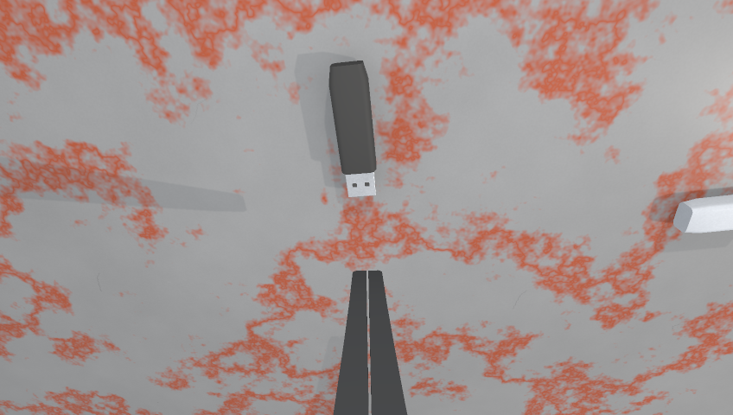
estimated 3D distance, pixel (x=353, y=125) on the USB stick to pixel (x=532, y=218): 9.4 cm.
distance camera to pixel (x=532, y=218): 16.4 cm.
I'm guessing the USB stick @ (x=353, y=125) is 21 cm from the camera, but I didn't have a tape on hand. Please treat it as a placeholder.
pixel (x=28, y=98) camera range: 14.2 cm.
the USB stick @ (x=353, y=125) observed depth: 13.4 cm.
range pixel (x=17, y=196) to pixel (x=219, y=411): 18.3 cm.
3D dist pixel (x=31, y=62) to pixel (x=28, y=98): 1.6 cm.
